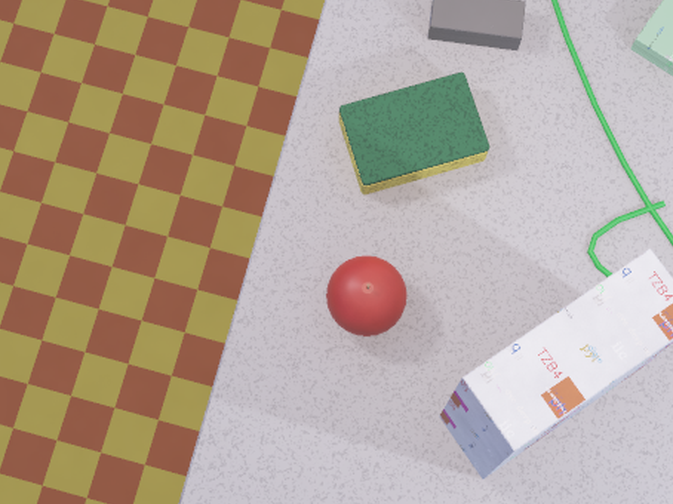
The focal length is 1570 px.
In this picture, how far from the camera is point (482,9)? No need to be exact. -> 135 centimetres
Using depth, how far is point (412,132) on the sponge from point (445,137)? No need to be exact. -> 3 centimetres
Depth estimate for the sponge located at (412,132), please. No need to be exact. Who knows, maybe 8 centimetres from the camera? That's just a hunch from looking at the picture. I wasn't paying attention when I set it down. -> 132 centimetres
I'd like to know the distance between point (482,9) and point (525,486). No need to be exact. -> 41 centimetres
